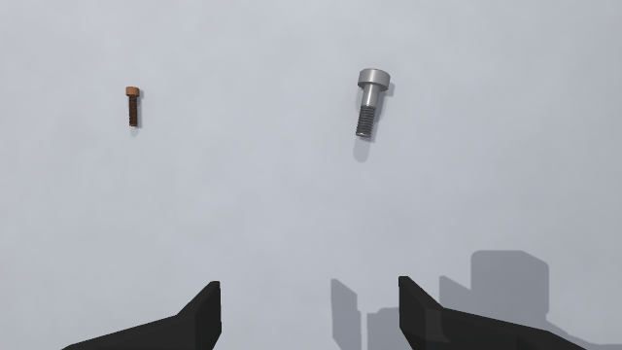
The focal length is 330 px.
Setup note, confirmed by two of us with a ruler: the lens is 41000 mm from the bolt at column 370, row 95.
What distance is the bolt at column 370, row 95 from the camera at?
It looks closer to 240 mm, so I'd double-check that 41000 mm.
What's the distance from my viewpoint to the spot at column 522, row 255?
257 mm
